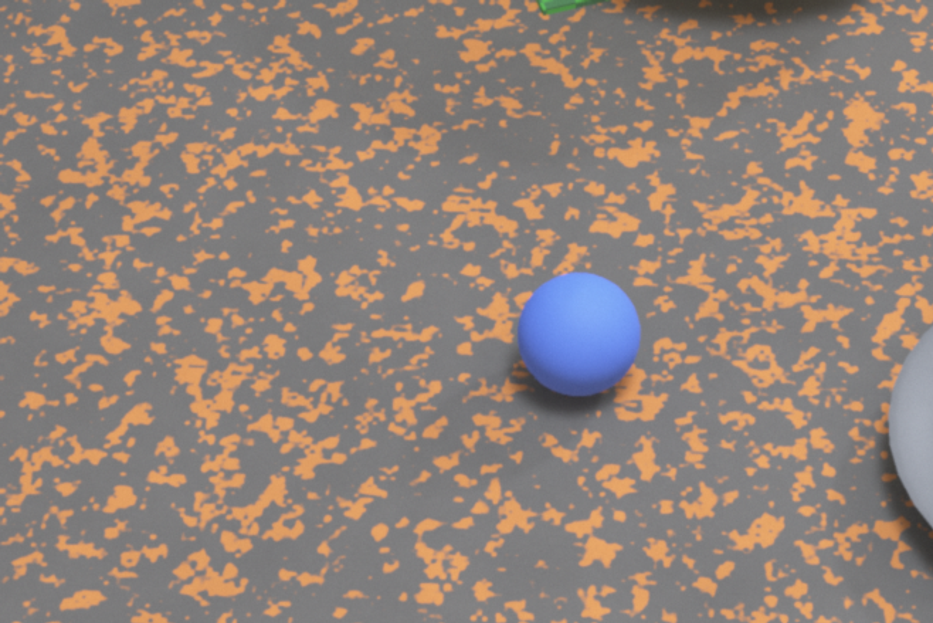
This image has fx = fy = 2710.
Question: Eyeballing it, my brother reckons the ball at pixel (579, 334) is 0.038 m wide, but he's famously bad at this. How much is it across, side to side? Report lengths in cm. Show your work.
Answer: Distance from the camera ~ 86.6 cm
Opposite edges: (518, 334), (638, 334)
Span in the image = 638 - 518 = 120 px
Real span = distance from the camera * span in the image / focal length = 86.6 * 120 / 2710 = 3.8 cm
